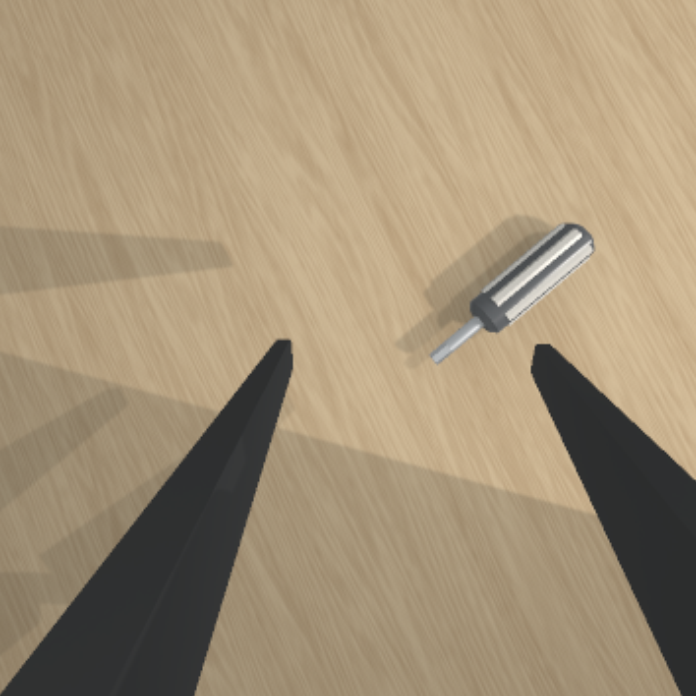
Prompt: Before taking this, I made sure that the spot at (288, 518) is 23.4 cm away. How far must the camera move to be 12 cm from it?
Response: 11.4 cm

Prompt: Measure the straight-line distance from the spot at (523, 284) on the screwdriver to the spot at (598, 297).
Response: 5.1 cm

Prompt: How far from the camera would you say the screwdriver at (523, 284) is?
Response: 18.6 cm

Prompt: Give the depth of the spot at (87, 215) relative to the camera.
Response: 23 cm

